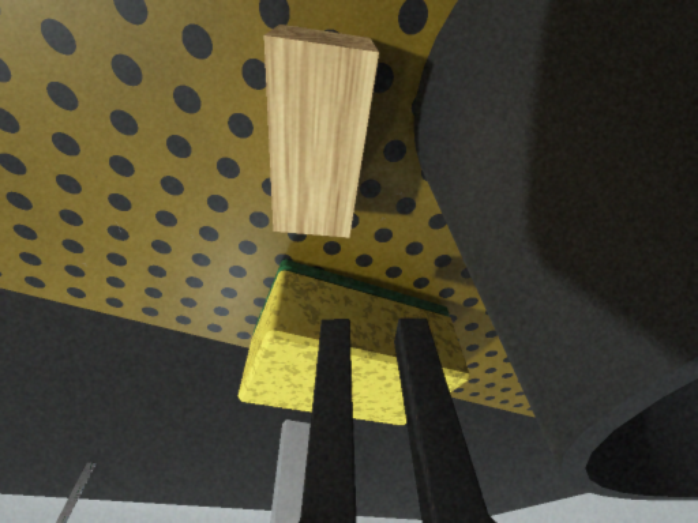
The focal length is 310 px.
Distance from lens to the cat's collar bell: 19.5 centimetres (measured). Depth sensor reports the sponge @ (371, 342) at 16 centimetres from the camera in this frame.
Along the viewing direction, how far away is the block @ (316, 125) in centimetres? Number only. 9.9
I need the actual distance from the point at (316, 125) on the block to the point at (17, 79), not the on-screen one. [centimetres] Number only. 11.8
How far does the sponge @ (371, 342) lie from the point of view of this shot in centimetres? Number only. 16
